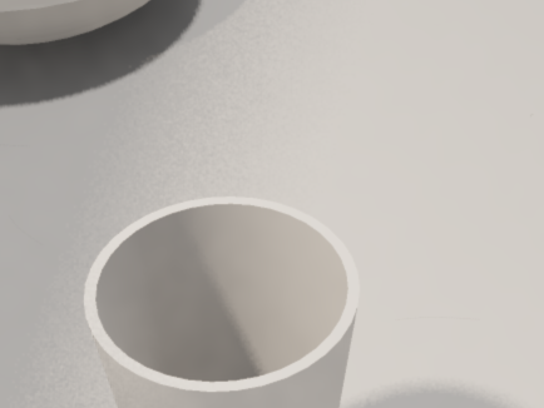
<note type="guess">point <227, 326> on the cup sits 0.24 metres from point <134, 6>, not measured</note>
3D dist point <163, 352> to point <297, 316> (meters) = 0.042
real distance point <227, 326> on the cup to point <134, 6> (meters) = 0.238
